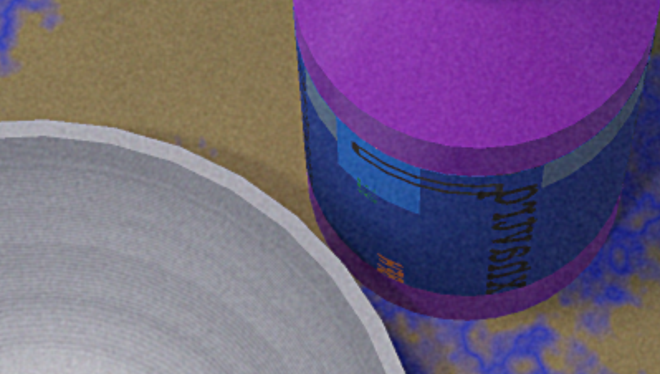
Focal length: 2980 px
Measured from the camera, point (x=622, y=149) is 50.8 cm away.
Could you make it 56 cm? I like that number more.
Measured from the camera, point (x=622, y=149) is 50.8 cm away.
